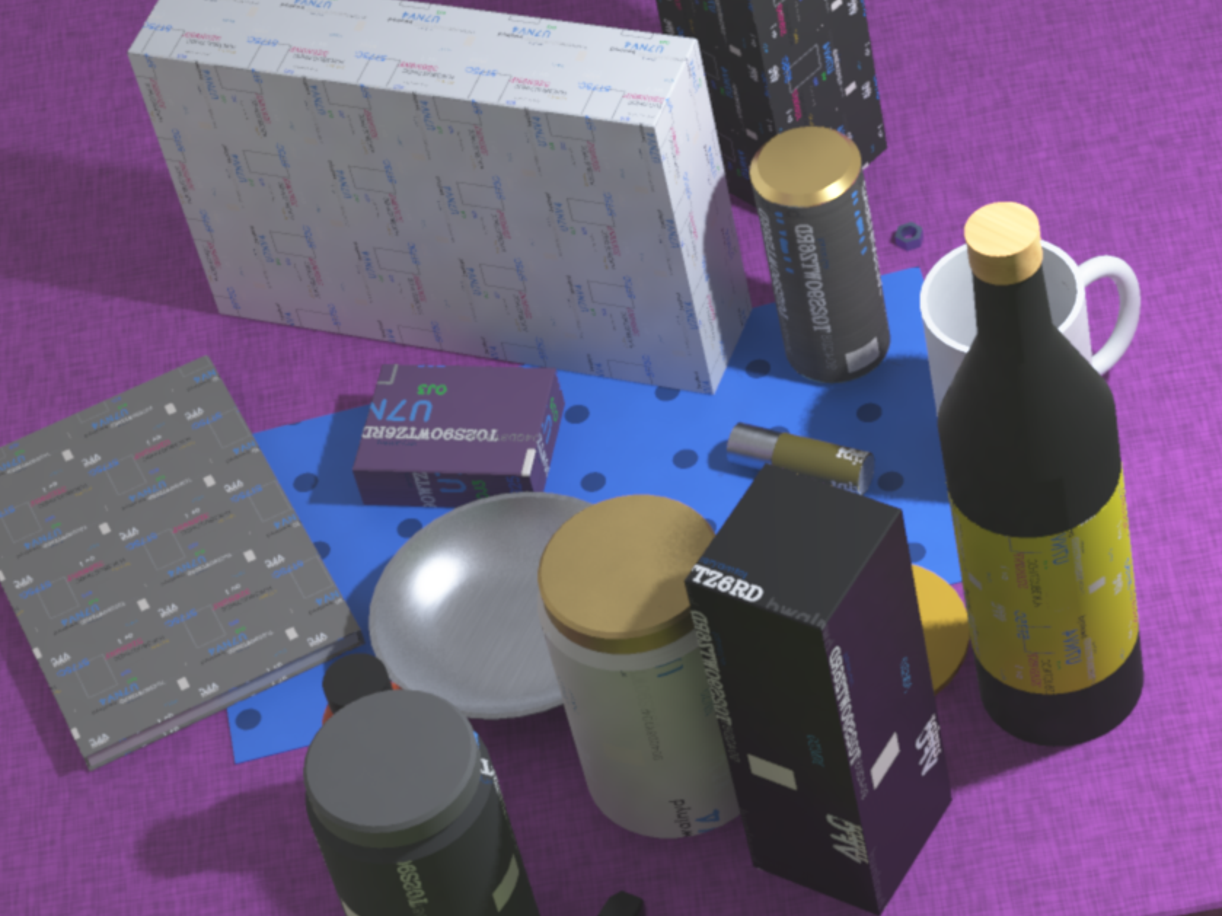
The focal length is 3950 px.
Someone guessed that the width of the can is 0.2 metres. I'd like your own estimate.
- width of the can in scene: 0.05 metres
